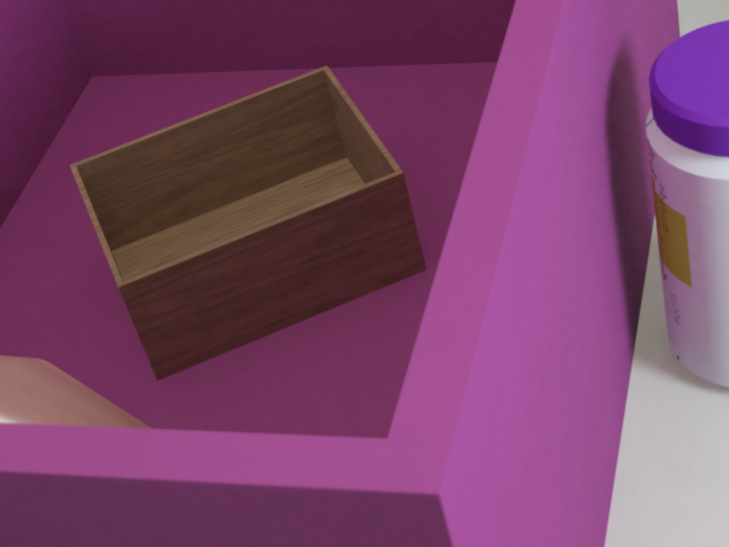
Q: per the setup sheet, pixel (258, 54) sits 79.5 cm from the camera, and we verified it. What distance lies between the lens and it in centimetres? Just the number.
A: 79.5
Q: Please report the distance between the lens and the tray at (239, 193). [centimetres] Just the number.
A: 71.4
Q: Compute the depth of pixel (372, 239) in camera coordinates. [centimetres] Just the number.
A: 63.7
